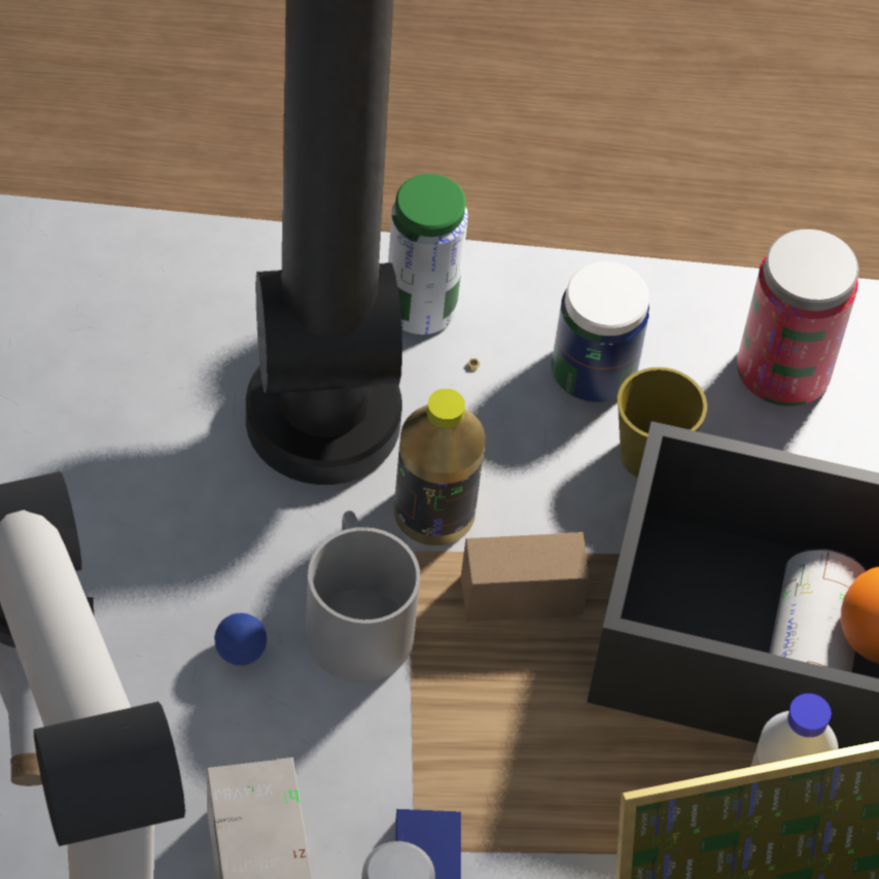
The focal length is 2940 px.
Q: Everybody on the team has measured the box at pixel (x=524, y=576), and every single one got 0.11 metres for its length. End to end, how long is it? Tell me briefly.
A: Using the given value, 0.11 metres.
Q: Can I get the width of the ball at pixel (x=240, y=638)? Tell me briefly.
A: 0.04 metres
